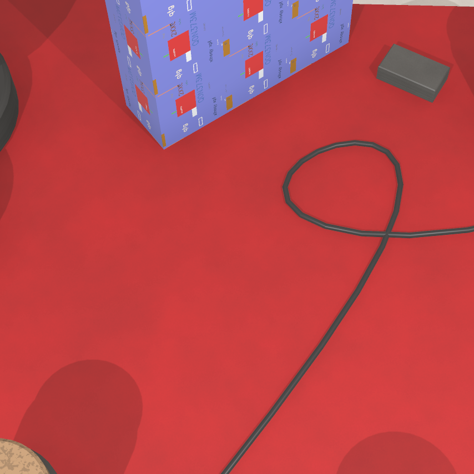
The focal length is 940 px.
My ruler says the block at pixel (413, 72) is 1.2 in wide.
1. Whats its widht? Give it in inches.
1.2 in
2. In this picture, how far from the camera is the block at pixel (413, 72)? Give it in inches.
28.4 in
